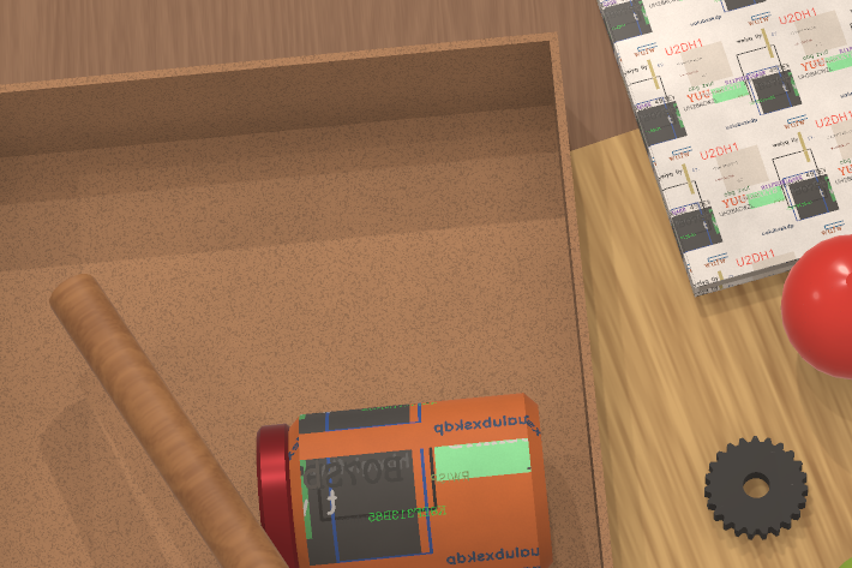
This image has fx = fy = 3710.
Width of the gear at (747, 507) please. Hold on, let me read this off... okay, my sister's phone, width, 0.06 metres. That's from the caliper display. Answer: Close to 0.05 metres.
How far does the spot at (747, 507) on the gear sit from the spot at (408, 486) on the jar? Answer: About 0.17 metres, straight-line.
